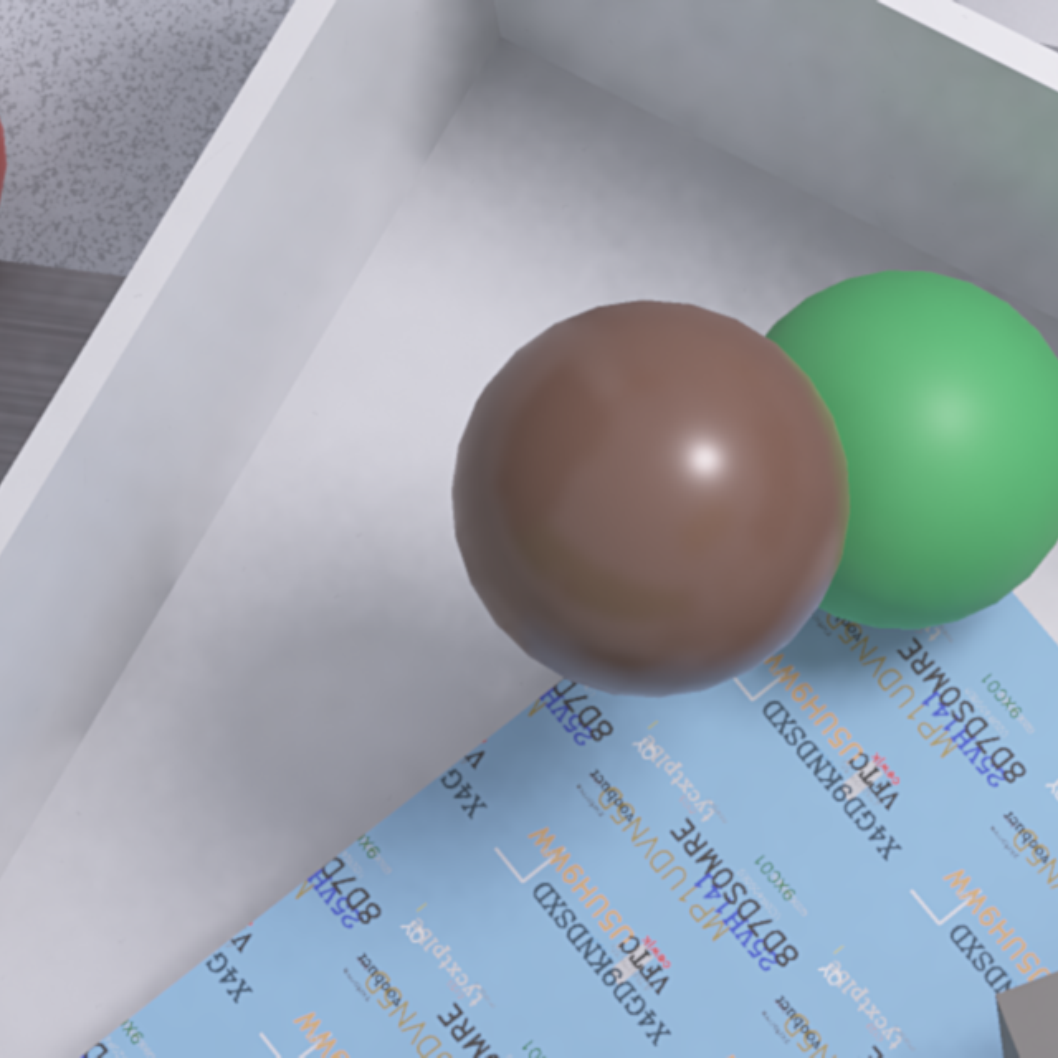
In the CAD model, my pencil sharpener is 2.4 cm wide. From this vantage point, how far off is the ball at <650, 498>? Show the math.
Real size ≈ 6.8 cm
Edges: (452, 498), (848, 498)
Size in pixels = 848 - 452 = 396 px
Focal length ≈ 4390 px
Distance = focal length · real size / size in pixels = 4390 · 6.8 / 396 = 75.4 cm
